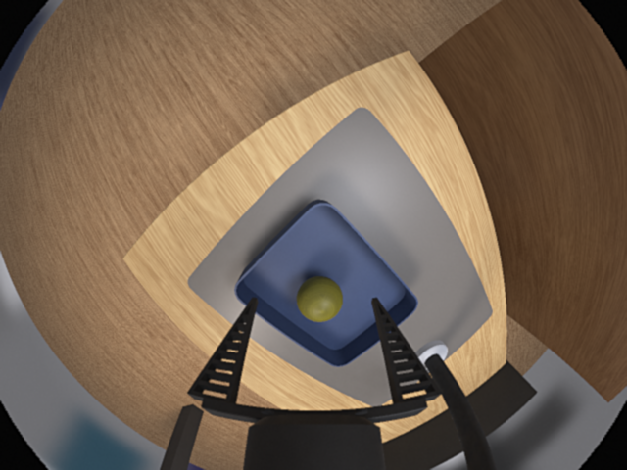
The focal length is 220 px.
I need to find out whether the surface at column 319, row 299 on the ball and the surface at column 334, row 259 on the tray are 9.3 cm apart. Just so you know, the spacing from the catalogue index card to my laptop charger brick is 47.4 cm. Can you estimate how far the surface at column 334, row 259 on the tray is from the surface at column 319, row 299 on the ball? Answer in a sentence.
It's about 7.4 cm.
